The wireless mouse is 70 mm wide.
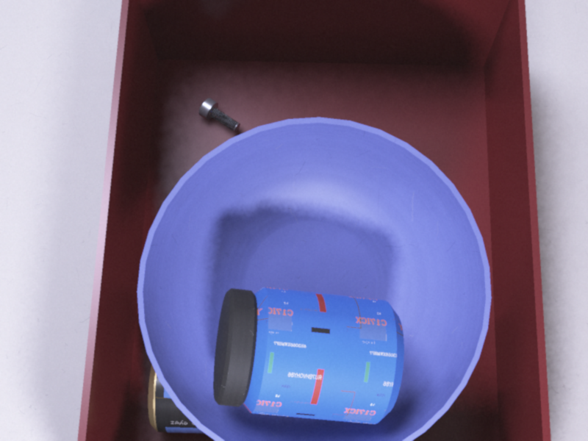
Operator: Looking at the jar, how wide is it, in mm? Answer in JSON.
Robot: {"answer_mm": 67}
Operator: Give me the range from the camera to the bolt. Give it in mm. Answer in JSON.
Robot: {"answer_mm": 694}
